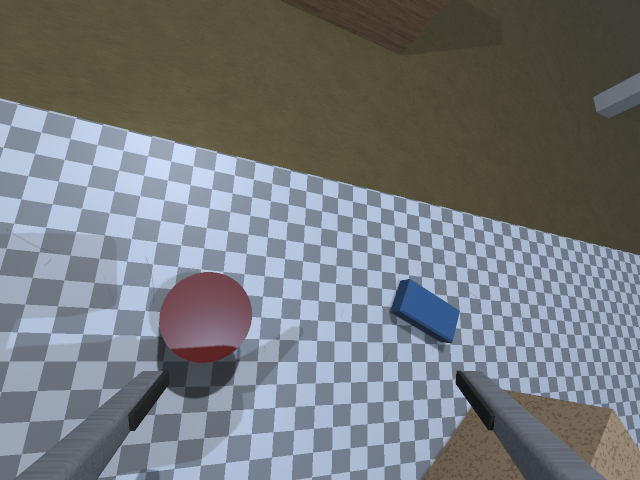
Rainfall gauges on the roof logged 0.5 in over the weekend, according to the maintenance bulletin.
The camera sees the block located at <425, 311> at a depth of 8.9 in.
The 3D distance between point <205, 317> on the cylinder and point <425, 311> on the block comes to 5.7 in.
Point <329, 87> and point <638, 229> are 79.5 in apart.
